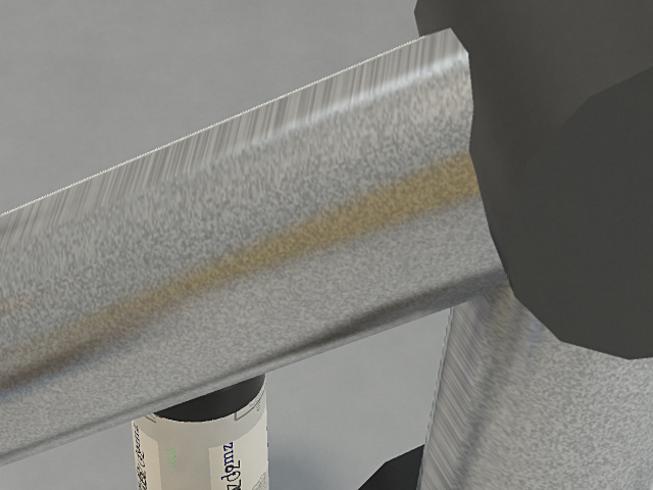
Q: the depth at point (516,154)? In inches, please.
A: 19.4 inches.
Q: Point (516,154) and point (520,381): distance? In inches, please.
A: 4.2 inches.
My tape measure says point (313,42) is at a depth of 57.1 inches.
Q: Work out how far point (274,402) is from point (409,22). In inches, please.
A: 17.9 inches.
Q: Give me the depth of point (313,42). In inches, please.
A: 57.1 inches.
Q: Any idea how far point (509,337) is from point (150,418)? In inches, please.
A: 15.1 inches.
